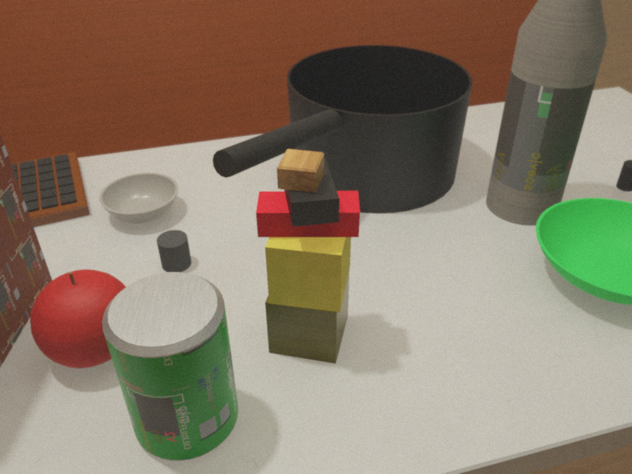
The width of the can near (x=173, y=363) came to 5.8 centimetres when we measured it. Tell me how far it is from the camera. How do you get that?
True size = 5.8 cm (as stated)
Edge pixels: (119, 383), (230, 349)
Size in the image = √((230 - 119)² + (383 - 349)²) = 116 px
Focal length ≈ 600 px
Depth = focal length · true size / size in the image = 600 · 5.8 / 116 = 30.0 cm
